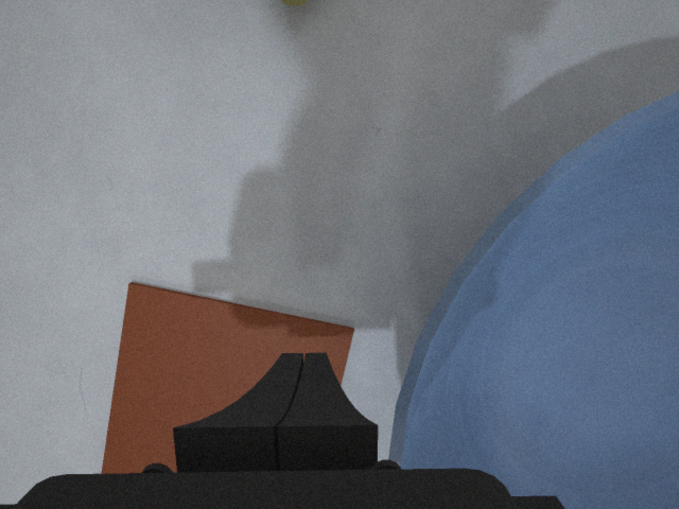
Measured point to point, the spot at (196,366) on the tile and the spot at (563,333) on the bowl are 13.3 cm apart.
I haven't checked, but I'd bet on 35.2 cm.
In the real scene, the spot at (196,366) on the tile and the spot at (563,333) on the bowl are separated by 13.3 cm, point to point.
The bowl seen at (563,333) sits 14.4 cm from the camera.
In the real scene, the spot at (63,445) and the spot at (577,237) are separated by 19.9 cm, point to point.
